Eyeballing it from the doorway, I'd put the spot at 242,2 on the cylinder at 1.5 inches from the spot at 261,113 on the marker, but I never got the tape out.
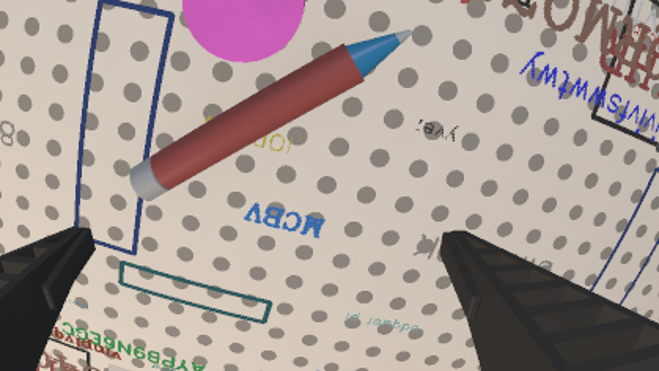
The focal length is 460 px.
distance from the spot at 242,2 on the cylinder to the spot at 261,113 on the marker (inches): 2.1
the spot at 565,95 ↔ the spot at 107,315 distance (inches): 11.5
